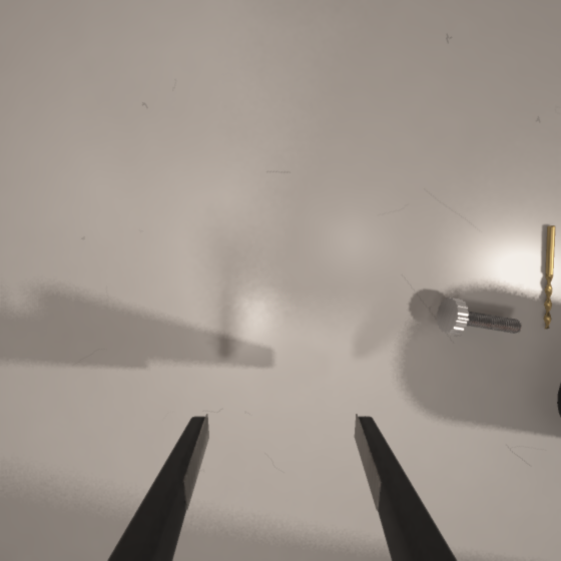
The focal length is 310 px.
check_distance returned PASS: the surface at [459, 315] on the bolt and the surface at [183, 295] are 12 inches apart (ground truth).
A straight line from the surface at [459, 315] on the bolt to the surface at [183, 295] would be 12 inches long.
